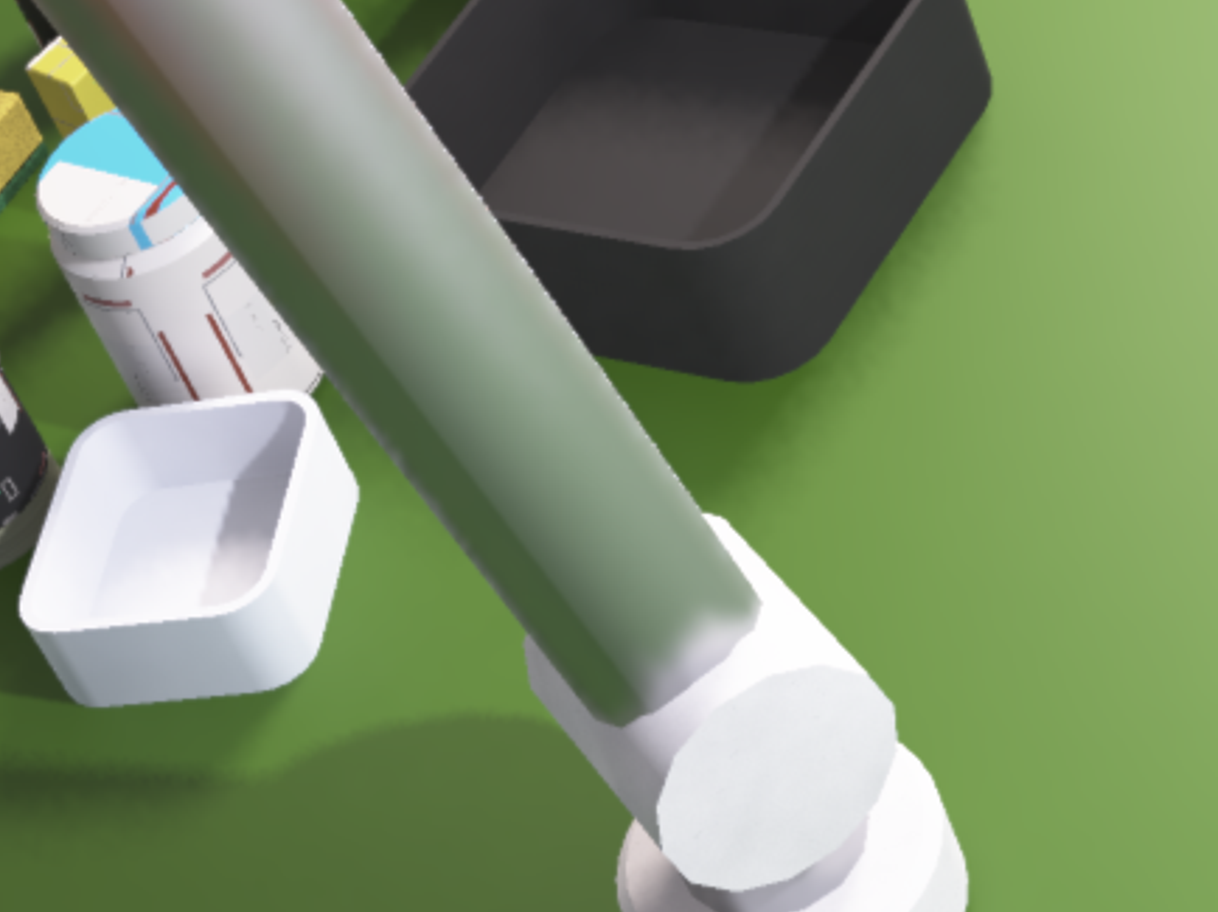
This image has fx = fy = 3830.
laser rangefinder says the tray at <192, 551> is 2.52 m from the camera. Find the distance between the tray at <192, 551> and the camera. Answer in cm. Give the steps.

Depth ≈ 252.0 cm (given)
No estimate is needed, so the answer is 252.0 cm.
